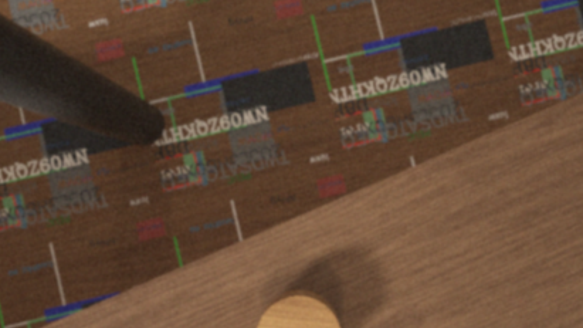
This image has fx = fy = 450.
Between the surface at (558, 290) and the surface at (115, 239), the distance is 855 mm.
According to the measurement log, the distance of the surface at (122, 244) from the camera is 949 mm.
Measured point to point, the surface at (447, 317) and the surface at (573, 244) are 99 mm apart.
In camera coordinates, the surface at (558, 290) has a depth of 294 mm.
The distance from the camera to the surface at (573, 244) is 296 mm.
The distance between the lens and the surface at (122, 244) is 949 mm.
